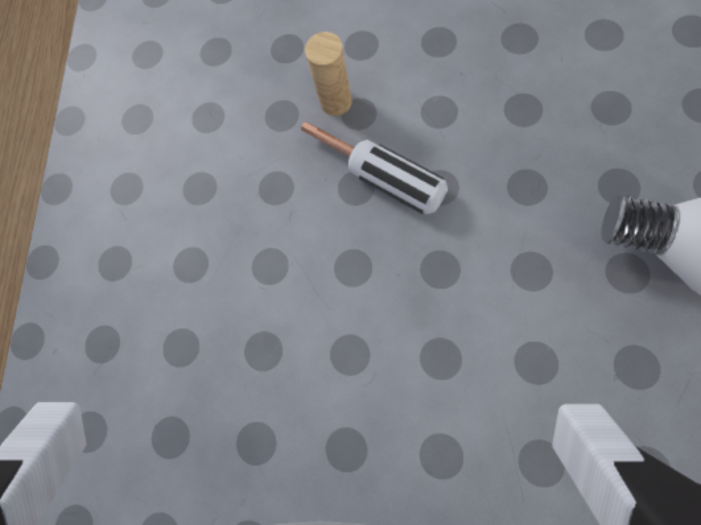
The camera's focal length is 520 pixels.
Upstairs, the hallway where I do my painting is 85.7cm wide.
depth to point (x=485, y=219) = 29.9cm.
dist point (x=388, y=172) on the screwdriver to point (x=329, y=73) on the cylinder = 6.3cm.
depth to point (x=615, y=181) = 29.7cm.
